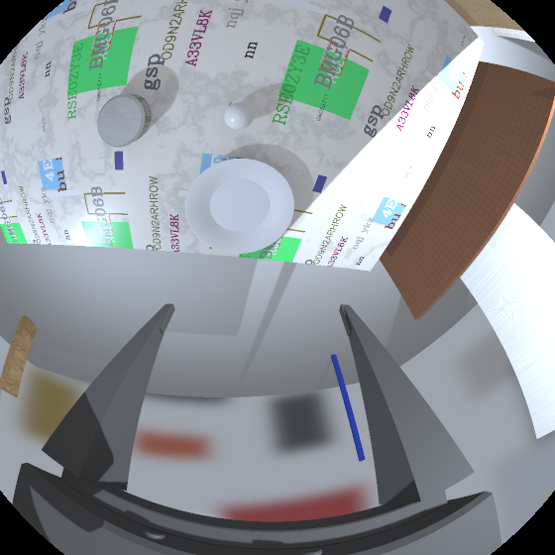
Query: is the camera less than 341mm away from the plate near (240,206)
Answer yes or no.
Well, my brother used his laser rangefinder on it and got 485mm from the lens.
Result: no
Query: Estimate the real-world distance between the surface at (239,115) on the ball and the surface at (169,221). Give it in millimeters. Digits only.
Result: 306
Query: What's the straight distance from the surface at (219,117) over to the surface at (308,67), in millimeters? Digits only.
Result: 202
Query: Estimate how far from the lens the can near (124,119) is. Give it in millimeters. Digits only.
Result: 251
